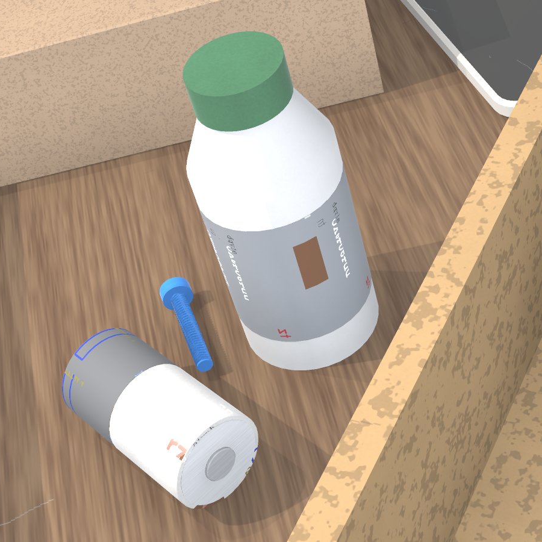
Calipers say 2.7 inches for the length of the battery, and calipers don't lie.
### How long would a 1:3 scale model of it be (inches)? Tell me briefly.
That comes to 0.9 inches.

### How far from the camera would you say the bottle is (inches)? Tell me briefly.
It's 14.5 inches away.

